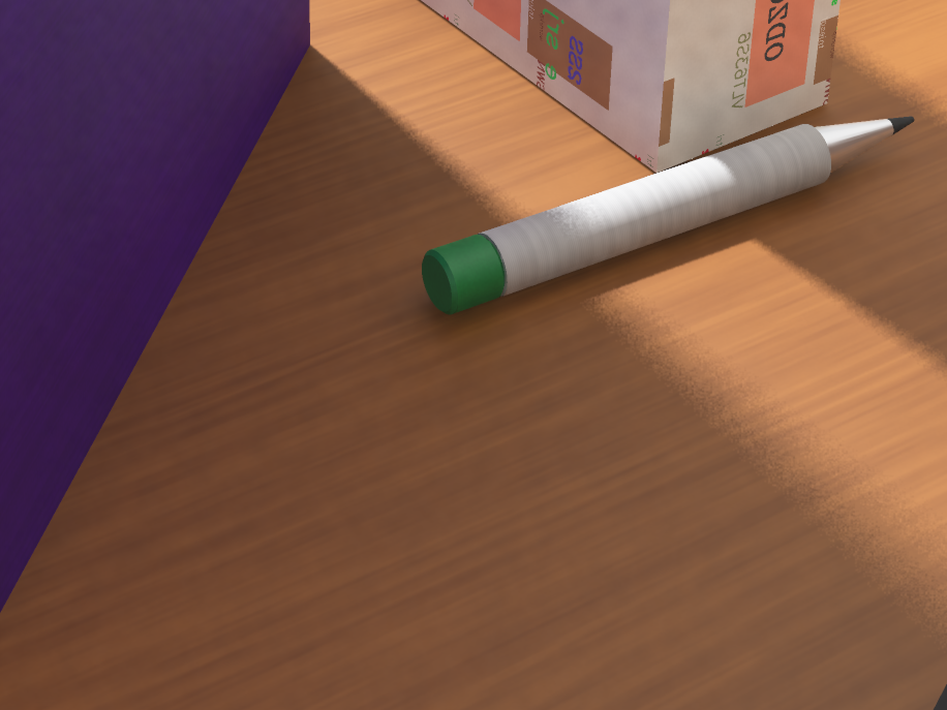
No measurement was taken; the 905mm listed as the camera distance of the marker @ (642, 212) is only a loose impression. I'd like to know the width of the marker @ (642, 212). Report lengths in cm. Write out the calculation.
Depth ≈ 57.5 cm
Edges: (659, 173), (679, 233)
Size in the image = √((679 − 659)² + (233 − 173)²) = 63 px
Focal length ≈ 2400 px
Actual size = depth × size in the image / focal length = 57.5 × 63 / 2400 = 1.5 cm
